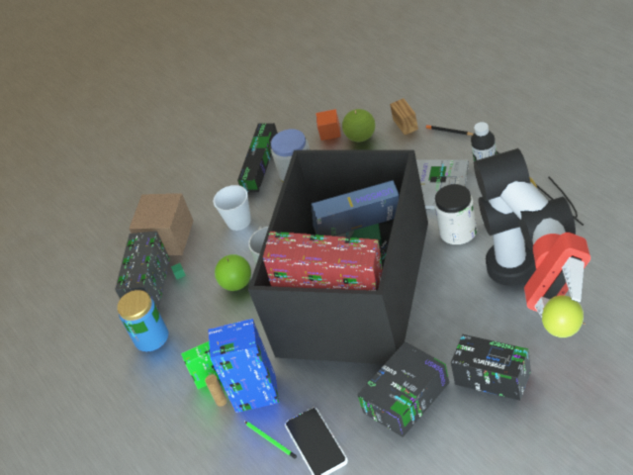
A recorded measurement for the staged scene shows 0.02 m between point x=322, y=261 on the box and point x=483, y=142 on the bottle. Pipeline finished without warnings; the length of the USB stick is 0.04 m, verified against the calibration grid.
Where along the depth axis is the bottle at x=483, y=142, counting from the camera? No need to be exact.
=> 2.3 m
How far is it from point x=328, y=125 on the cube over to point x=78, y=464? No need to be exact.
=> 1 m
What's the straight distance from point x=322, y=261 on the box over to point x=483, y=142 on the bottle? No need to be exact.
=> Roughly 0.6 m. The 0.02 m figure must have the wrong number or unit.
